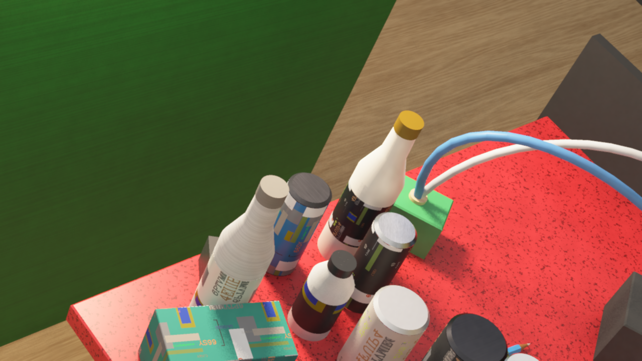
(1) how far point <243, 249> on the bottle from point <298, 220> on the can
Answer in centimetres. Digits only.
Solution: 14
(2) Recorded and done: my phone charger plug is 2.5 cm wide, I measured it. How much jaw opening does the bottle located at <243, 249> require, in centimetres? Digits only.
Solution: 5.9
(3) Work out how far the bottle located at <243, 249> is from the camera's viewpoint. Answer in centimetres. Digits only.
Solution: 118.8
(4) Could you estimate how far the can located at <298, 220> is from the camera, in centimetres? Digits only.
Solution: 131.5
